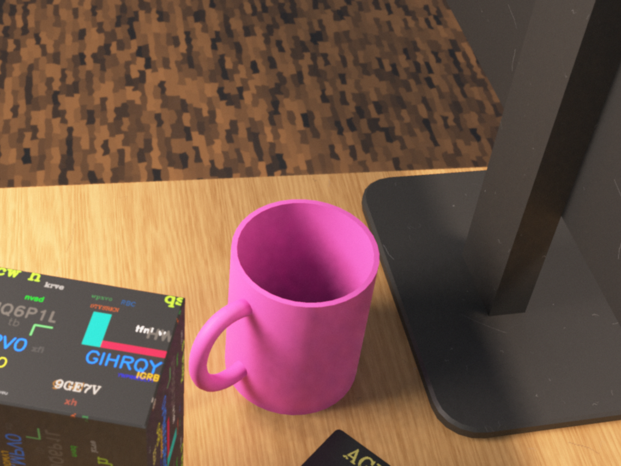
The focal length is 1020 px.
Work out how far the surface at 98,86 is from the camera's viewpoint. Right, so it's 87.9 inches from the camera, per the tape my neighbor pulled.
87.9 inches
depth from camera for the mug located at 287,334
21.5 inches
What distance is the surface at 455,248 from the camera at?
27.3 inches
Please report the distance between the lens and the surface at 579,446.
23.7 inches
